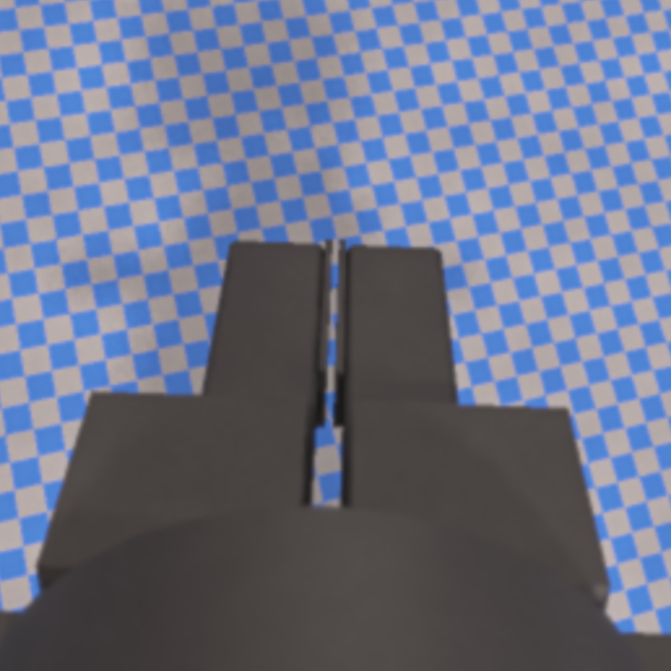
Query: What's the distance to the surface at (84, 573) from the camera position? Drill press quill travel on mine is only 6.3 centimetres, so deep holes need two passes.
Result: about 9.1 centimetres
